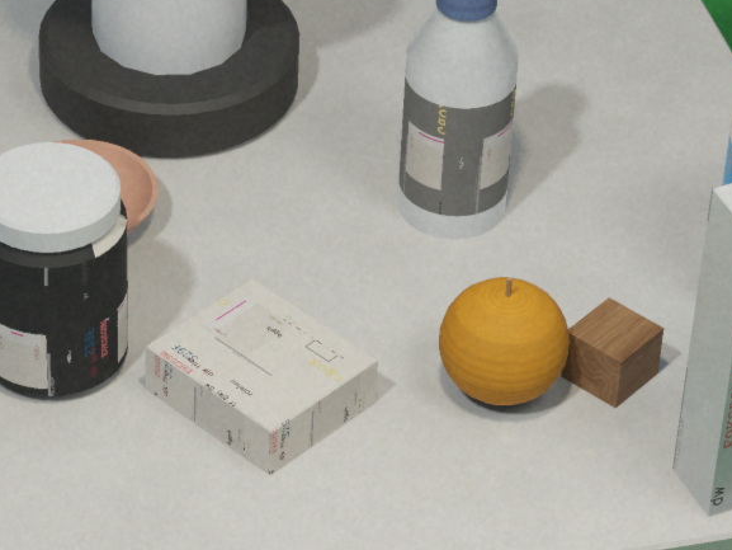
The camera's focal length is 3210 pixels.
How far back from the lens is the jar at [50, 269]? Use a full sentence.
The jar at [50, 269] is at a depth of 4.8 ft.

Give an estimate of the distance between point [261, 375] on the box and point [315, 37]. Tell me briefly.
Straight-line distance, point [261, 375] on the box to point [315, 37]: 1 ft.

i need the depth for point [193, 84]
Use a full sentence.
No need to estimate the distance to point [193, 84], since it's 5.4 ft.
Relative to the camera, point [193, 84] sits at a depth of 5.4 ft.

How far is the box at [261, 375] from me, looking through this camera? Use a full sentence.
Measured from the camera, the box at [261, 375] is 4.9 ft away.

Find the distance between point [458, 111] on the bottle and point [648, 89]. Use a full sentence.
As the crow flies, point [458, 111] on the bottle to point [648, 89] is 0.6 ft.

